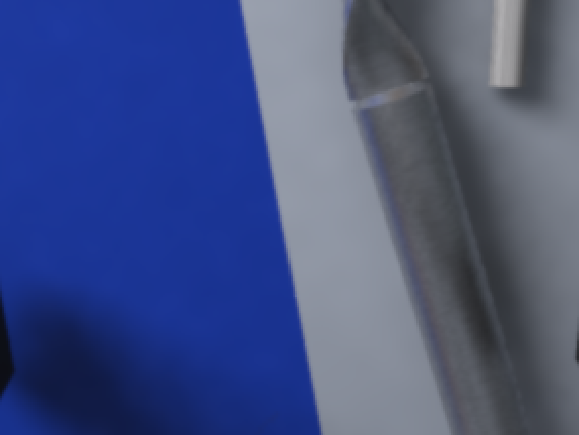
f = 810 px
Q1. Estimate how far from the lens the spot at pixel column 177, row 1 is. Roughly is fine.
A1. 12 cm.

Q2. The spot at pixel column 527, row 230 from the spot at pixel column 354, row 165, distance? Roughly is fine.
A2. ~3 cm

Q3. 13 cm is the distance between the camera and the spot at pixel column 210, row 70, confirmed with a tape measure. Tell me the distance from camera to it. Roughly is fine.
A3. The depth is 13 cm.

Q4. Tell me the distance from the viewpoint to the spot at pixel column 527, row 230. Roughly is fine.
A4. The depth is 14 cm.

